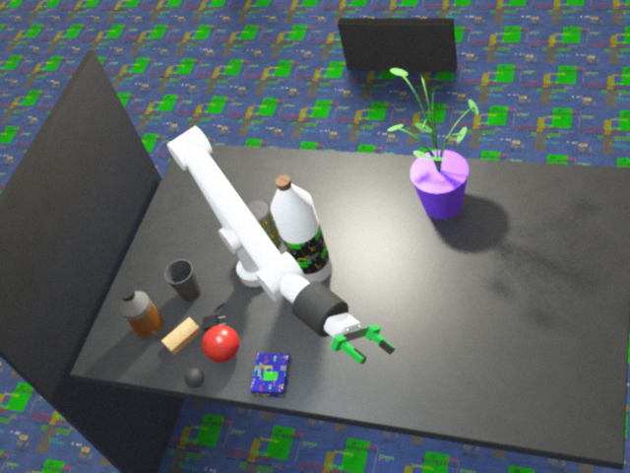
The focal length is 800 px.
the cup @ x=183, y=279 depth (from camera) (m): 1.9
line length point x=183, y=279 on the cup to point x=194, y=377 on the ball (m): 0.3
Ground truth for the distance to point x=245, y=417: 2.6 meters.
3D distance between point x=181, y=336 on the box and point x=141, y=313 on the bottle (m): 0.1
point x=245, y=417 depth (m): 2.6
